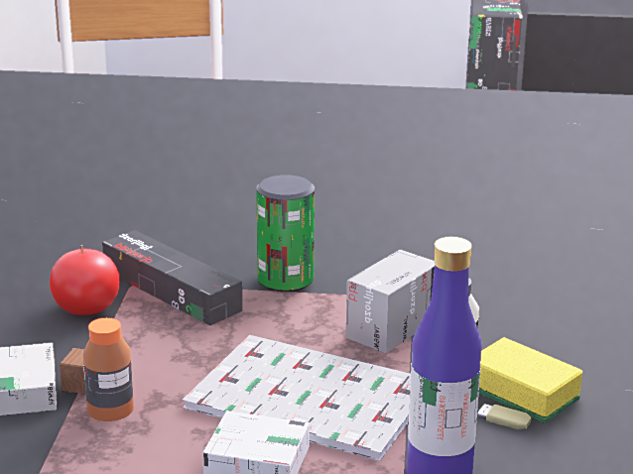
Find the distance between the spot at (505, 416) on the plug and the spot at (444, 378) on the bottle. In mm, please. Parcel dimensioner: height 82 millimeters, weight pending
Approx. 175 millimeters

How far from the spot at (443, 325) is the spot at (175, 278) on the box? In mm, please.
Approx. 441 millimeters

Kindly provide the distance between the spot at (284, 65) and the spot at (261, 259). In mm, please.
Approx. 3039 millimeters

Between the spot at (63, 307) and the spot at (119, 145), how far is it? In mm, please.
Approx. 536 millimeters

